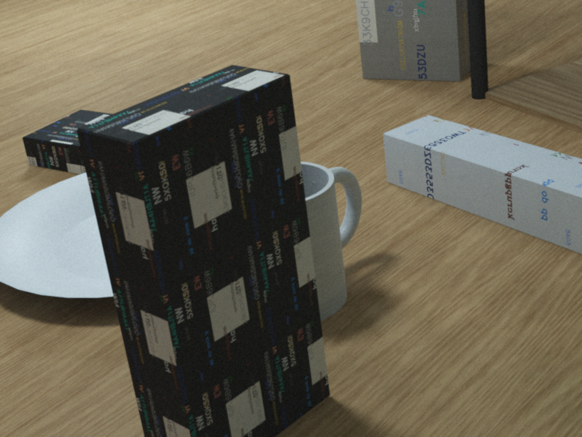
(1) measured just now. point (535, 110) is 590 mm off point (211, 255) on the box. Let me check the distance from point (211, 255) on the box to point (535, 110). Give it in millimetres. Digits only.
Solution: 590
